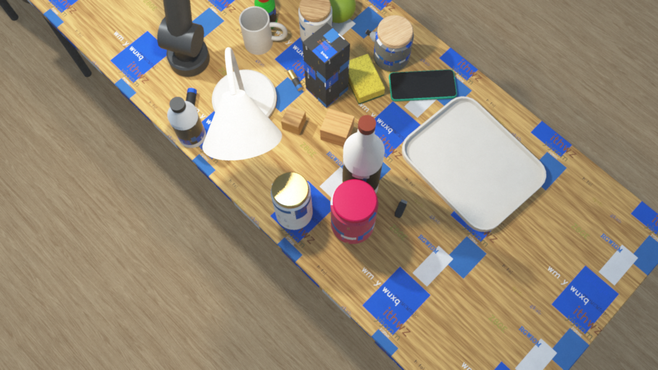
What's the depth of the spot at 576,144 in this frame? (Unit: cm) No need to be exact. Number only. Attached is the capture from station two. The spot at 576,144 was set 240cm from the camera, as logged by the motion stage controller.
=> 240
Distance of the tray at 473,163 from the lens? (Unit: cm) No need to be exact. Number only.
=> 150
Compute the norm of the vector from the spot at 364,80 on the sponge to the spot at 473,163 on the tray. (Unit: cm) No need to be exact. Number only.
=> 32
